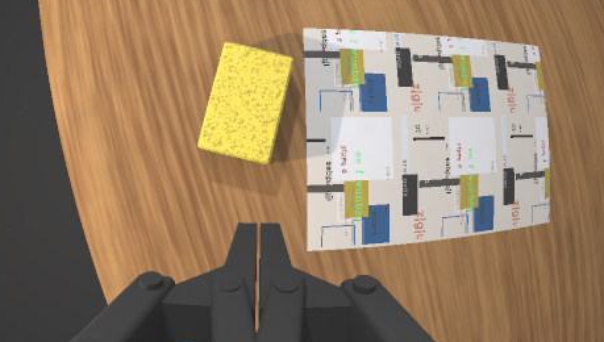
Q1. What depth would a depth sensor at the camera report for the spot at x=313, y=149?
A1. around 36.4cm

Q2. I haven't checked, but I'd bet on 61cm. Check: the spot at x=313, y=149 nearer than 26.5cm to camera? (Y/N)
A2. N

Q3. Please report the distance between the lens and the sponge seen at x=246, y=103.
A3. around 31.9cm

